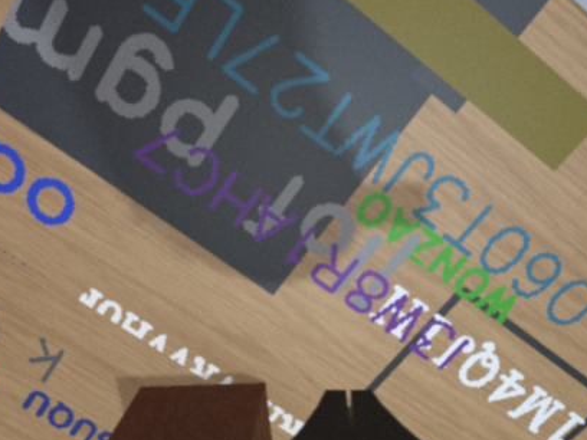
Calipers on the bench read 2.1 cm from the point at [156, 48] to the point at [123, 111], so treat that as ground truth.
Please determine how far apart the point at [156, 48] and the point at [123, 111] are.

2.1 cm

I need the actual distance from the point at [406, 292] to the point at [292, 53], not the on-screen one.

Straight line: 8.1 cm.

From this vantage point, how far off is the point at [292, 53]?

The camera is 15.2 cm from the point at [292, 53].

